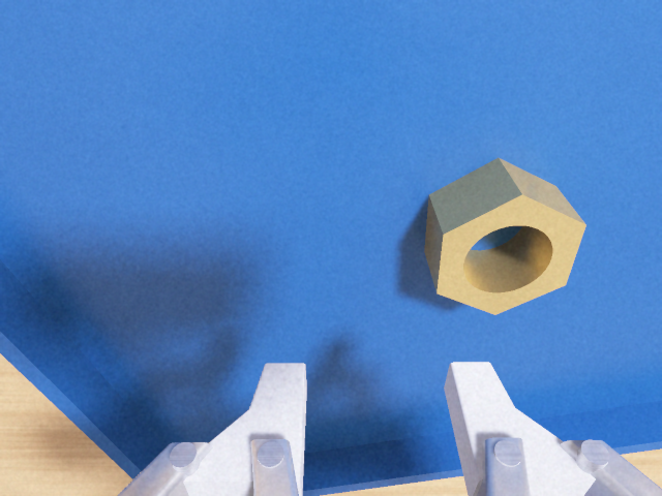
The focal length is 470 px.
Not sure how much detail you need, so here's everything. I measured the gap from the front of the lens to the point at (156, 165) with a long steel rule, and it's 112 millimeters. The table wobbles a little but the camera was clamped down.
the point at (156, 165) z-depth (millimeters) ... 112
